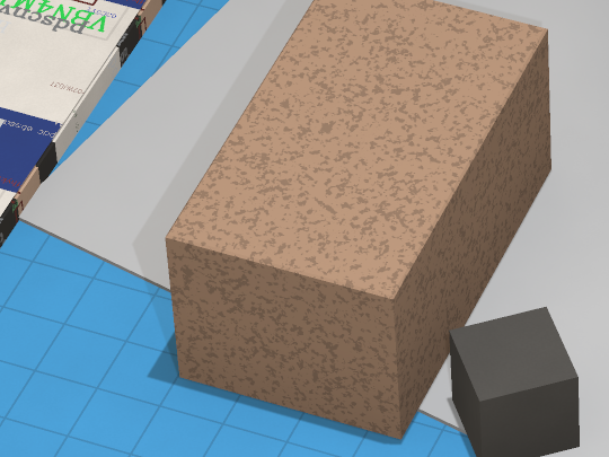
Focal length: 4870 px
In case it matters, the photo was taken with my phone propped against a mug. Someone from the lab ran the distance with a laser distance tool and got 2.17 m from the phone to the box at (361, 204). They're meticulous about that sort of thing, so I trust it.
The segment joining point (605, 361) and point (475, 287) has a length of 0.07 m.
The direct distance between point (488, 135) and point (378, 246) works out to 0.09 m.
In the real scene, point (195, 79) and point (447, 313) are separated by 0.23 m, point to point.
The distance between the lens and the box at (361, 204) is 2.17 m.
